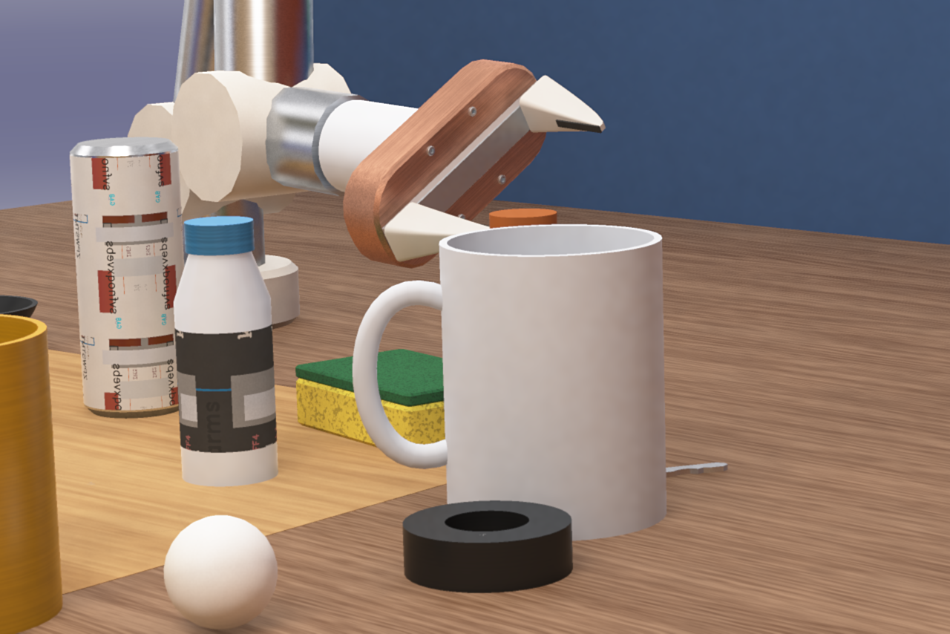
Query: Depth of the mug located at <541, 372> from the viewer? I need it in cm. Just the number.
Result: 99.9
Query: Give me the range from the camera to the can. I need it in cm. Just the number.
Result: 124.8
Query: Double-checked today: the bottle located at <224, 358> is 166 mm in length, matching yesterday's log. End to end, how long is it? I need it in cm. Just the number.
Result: 16.6
